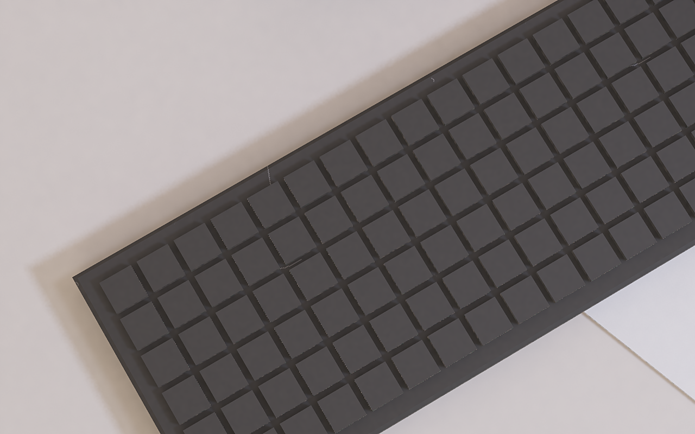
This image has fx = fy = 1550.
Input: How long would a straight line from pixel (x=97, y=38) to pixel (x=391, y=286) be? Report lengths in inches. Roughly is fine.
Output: 7 in.
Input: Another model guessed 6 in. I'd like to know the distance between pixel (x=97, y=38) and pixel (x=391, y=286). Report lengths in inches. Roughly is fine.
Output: 7 in.
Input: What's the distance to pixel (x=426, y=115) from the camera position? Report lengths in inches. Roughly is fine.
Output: 28 in.
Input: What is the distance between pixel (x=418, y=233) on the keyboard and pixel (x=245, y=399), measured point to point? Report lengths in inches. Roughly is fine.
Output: 4 in.
